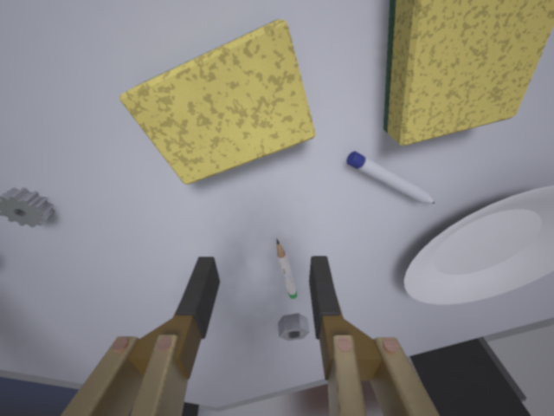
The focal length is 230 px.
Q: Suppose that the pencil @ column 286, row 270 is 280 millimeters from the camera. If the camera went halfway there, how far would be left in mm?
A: 140 millimeters.
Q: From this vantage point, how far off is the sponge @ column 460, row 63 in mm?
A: 131 millimeters.
